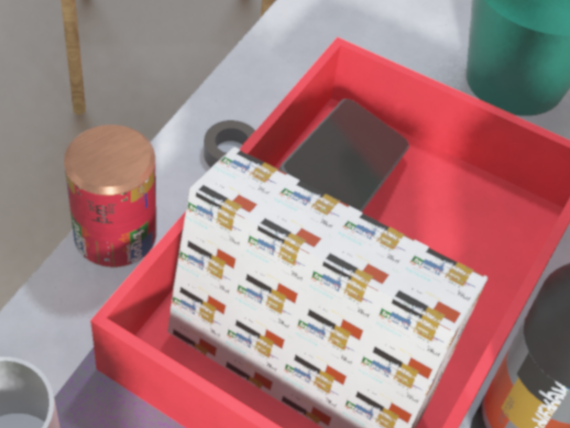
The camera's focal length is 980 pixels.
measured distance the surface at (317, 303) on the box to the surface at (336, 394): 83 mm
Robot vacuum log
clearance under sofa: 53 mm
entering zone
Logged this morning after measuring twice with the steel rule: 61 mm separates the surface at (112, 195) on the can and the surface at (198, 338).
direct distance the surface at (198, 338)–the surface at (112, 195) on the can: 61 mm
